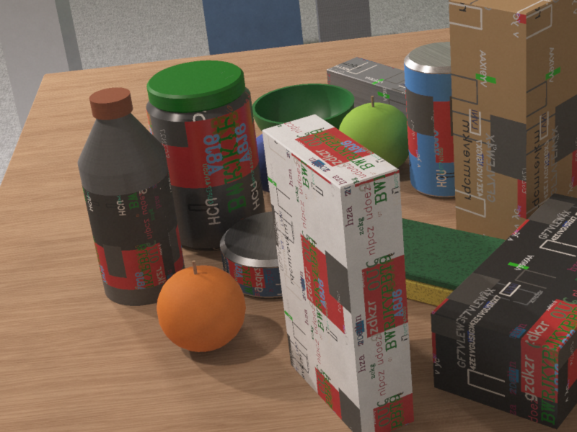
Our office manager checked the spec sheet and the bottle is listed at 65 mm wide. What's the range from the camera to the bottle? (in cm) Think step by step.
Real size ≈ 6.5 cm (given)
Endpoints: (85, 204), (171, 187)
Size in pixels = √((171 - 85)² + (204 - 187)²) = 88 px
Focal length ≈ 1110 px
Distance from the camera = focal length · real size / size in pixels = 1110 · 6.5 / 88 = 82.0 cm
